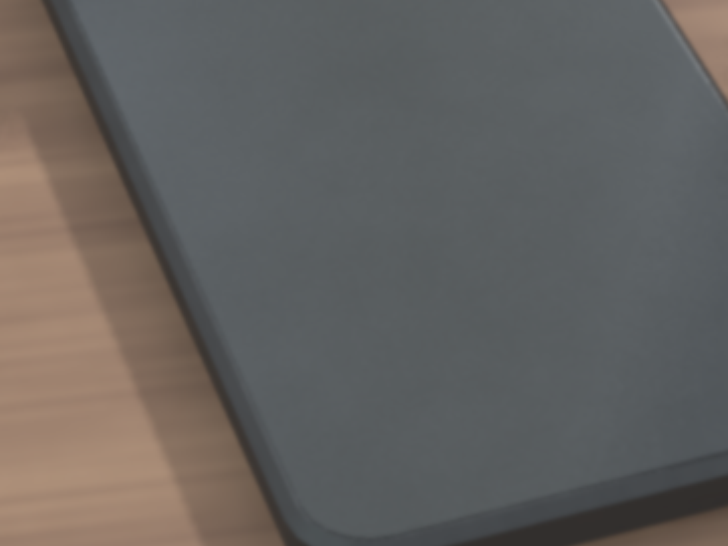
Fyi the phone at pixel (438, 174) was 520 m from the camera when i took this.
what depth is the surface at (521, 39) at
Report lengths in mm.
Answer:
I'd estimate 537 mm.
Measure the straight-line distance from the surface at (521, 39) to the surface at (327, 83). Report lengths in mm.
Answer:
The distance is about 26 mm.
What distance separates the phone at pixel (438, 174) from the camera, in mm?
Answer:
That 520 m doesn't fit this picture. I'd estimate 516 mm.
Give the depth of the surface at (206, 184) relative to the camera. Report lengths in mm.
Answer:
The surface at (206, 184) sits about 517 mm away.
